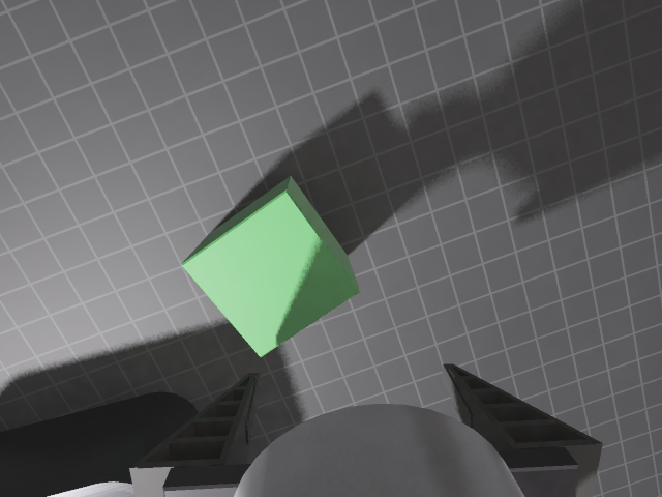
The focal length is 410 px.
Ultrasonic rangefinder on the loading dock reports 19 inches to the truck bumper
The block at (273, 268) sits 6 inches from the camera.
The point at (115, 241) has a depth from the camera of 7 inches.
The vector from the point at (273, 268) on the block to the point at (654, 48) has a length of 7 inches.
